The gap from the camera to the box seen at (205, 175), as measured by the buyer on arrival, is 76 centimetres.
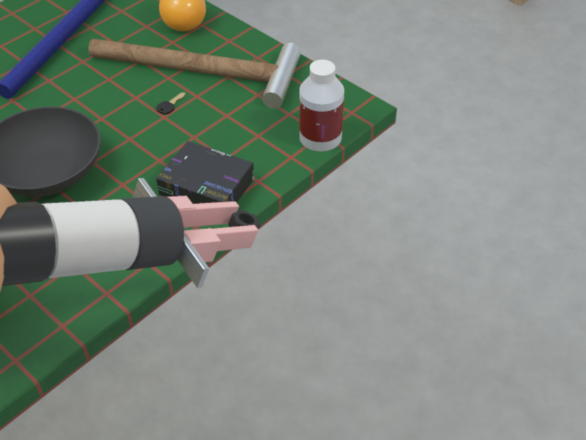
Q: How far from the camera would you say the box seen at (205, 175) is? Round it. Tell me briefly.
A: The depth is 76 centimetres.
